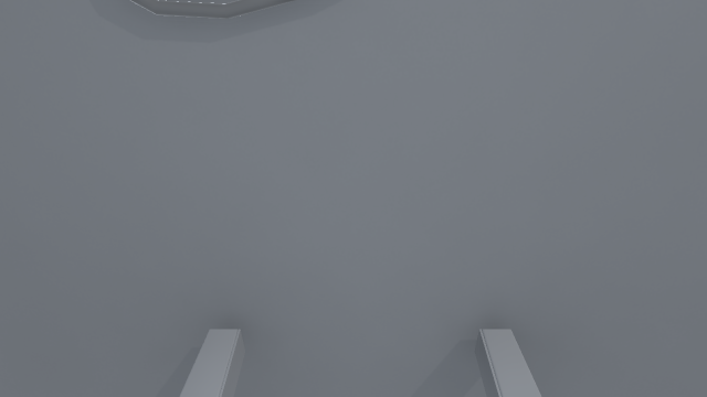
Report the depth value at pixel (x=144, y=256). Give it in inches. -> Looks like 5 inches.
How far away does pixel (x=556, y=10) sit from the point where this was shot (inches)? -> Somewhere near 4 inches.
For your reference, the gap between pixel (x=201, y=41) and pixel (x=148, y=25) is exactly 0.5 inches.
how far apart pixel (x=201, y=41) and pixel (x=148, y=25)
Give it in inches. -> From what you told me, 0.5 inches.
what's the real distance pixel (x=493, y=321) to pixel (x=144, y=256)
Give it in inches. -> It comes to 4 inches.
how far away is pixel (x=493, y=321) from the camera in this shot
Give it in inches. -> The depth is 5 inches.
